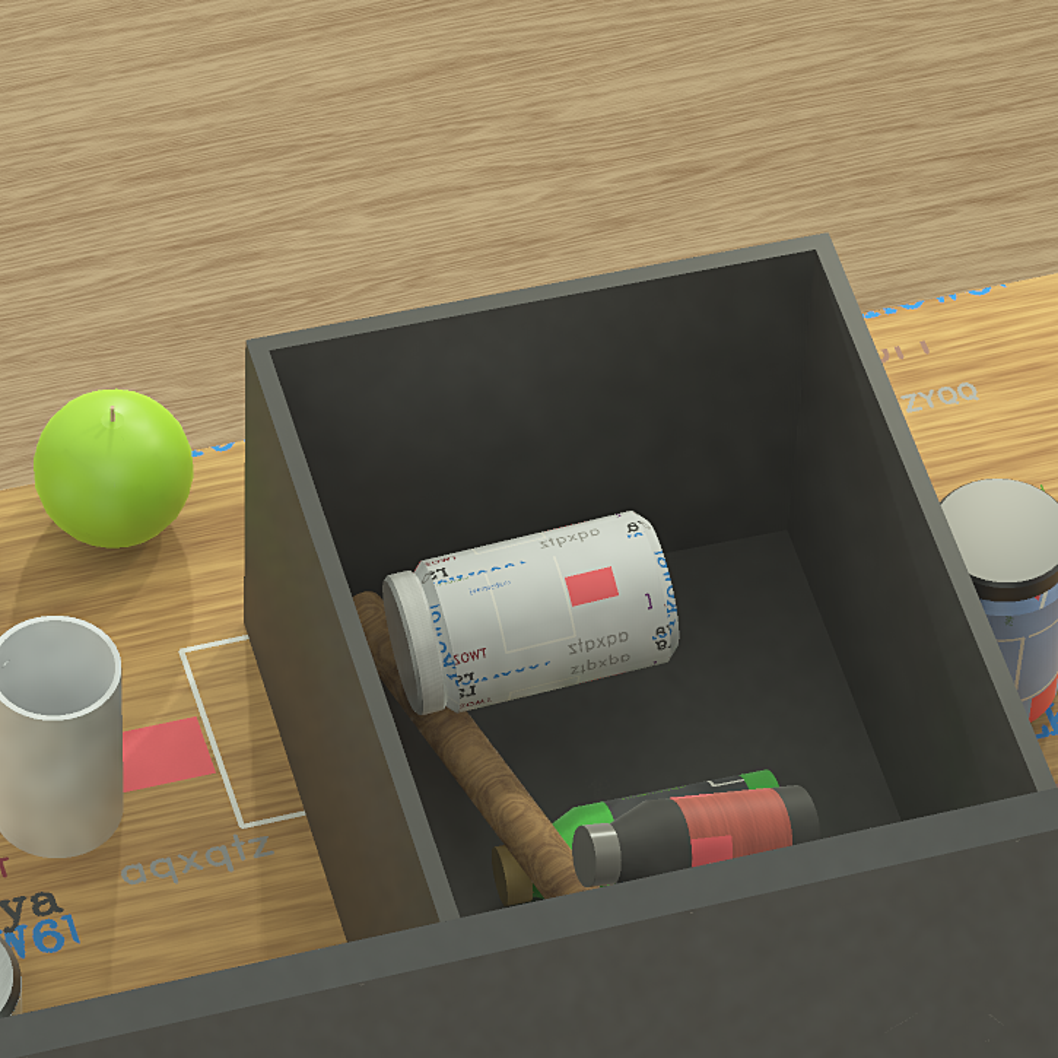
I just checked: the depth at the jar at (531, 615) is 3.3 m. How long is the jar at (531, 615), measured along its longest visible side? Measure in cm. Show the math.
Depth ≈ 330.0 cm (from the question)
Edges: (393, 647), (670, 581)
Apparent span = √((670 - 393)² + (647 - 581)²) = 285 px
Focal length ≈ 6870 px
Physical span = depth × apparent span / focal length = 330.0 × 285 / 6870 = 13.7 cm
